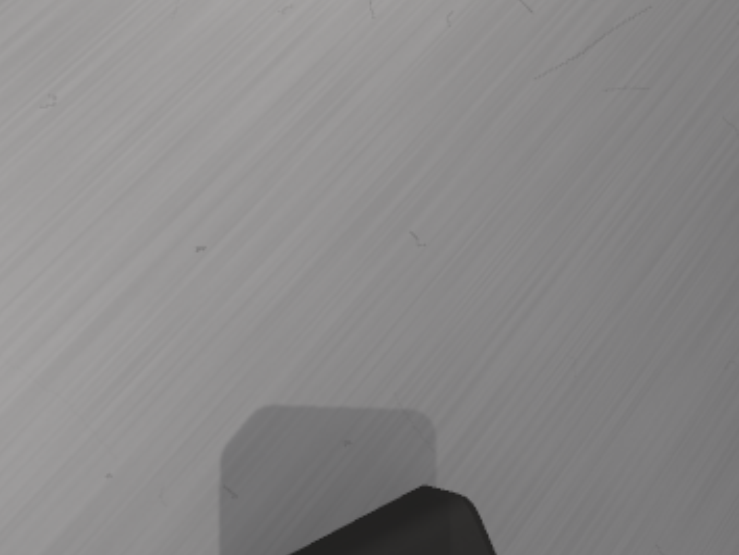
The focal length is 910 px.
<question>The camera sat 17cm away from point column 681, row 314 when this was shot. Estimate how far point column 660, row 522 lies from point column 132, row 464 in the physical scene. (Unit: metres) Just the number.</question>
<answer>0.093</answer>
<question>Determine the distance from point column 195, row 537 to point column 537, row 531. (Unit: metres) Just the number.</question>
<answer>0.057</answer>
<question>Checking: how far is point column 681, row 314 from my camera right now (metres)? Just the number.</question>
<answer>0.17</answer>
